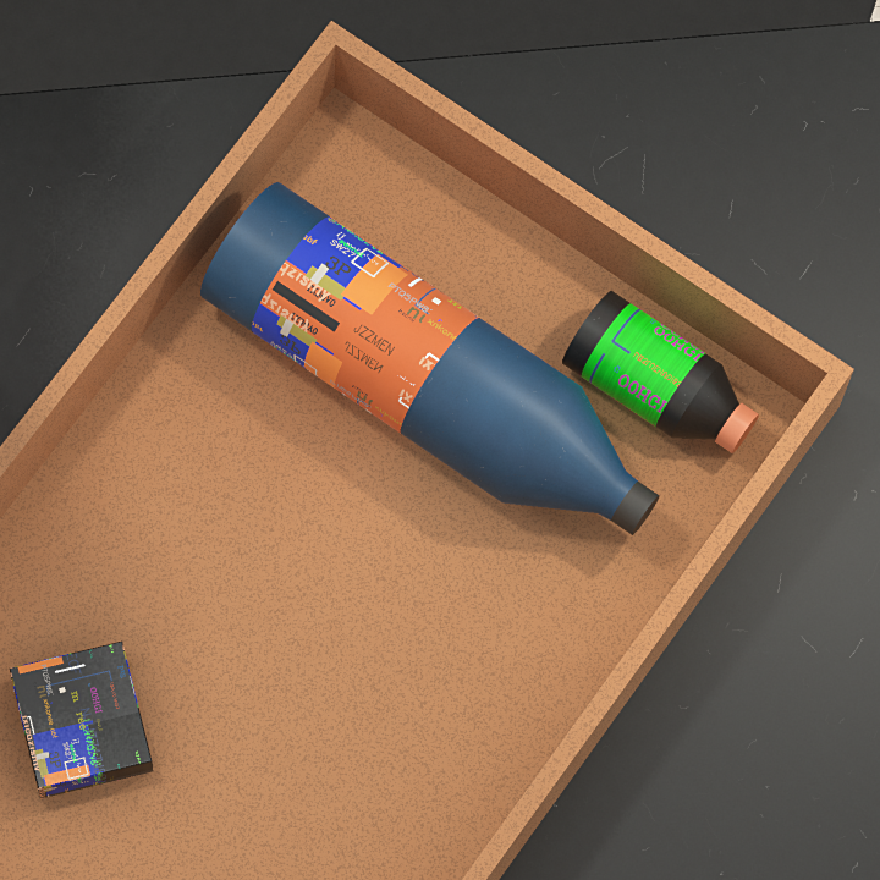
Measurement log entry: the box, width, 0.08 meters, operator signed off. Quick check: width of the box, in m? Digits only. 0.08
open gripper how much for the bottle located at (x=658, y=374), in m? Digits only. 0.06
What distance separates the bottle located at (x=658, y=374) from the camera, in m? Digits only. 3.22
